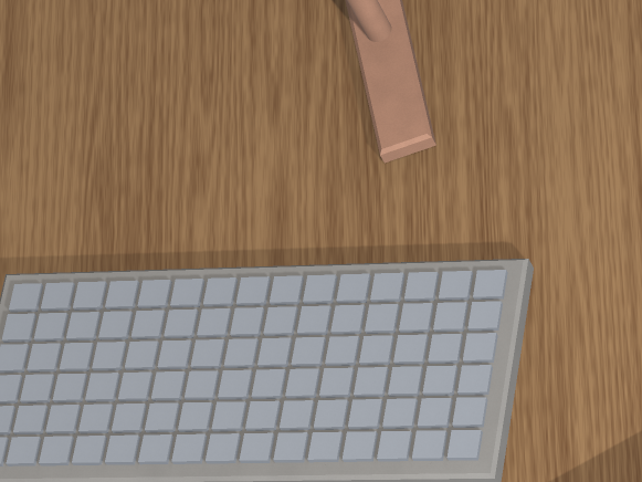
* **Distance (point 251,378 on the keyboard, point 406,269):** 0.1 metres.
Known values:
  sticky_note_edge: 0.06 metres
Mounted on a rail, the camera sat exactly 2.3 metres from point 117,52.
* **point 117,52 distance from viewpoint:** 2.3 metres.
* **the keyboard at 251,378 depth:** 2.13 metres.
